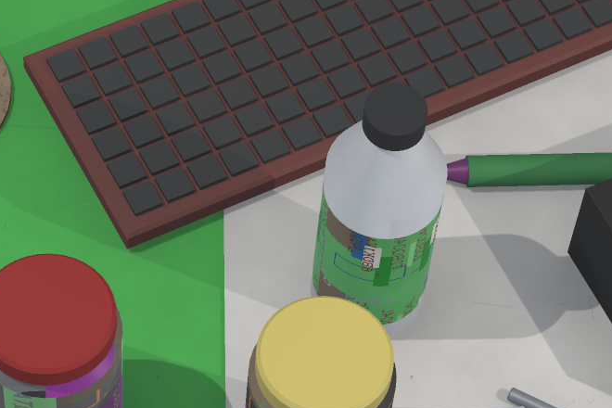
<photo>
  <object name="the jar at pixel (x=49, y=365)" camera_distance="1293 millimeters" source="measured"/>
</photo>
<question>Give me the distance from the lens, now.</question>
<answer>1293 millimeters</answer>
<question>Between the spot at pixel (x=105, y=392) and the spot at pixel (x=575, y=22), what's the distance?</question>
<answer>419 millimeters</answer>
